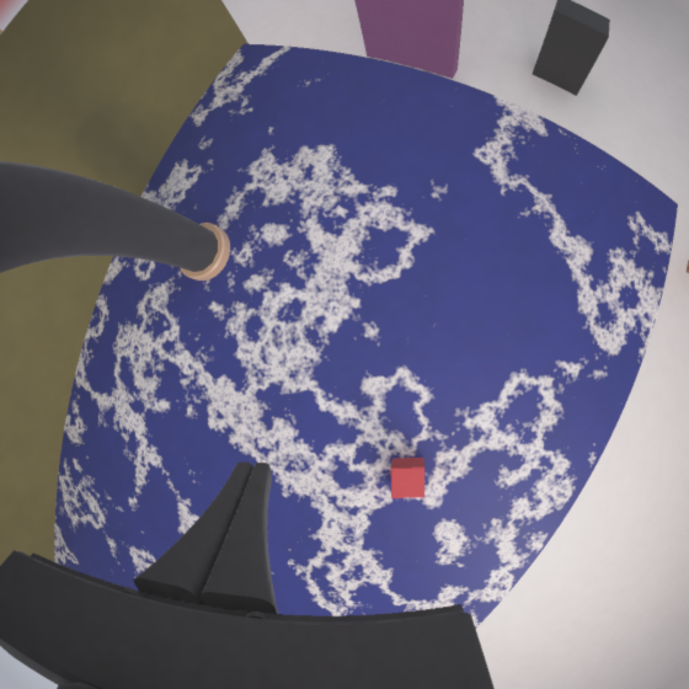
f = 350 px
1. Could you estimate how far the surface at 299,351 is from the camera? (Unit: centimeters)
It's roughly 46.9 centimeters from the lens.
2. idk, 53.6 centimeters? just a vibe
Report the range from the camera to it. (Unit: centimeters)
The surface at 299,351 sits about 46.9 centimeters away.
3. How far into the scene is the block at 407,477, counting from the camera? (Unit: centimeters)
About 39.6 centimeters.
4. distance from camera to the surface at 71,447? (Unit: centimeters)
56.5 centimeters, roughly.
